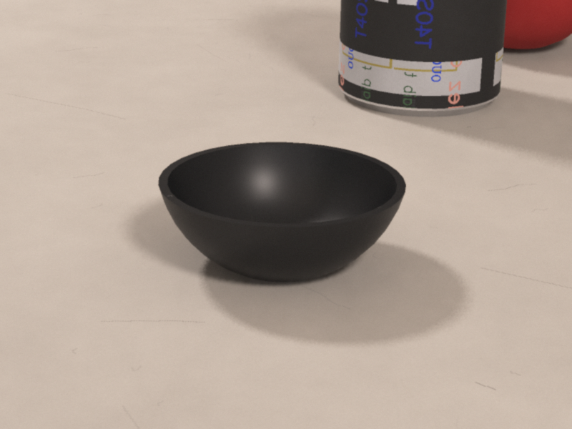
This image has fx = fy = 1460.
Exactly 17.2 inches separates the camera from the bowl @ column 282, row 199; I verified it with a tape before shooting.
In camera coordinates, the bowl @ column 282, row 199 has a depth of 17.2 inches.
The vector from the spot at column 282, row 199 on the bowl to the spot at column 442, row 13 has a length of 5.1 inches.
